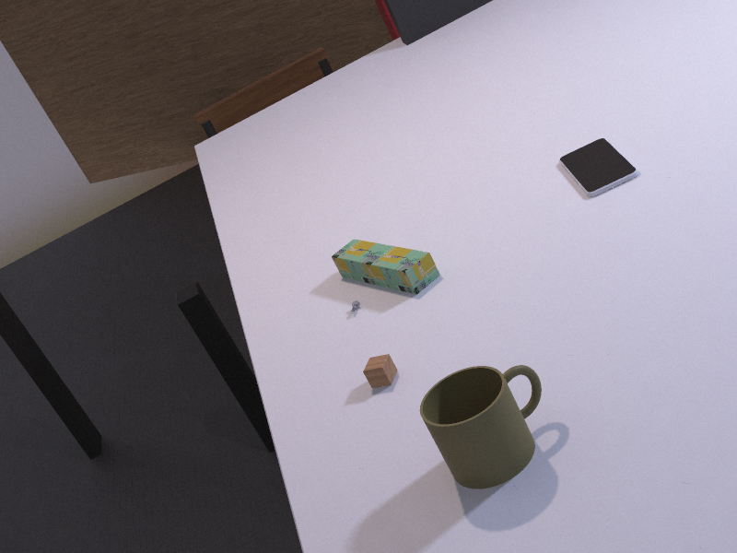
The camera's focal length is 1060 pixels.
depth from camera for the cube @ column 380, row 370 approx. 1278 millimeters
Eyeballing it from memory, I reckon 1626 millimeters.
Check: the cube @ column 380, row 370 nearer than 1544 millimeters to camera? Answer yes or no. yes
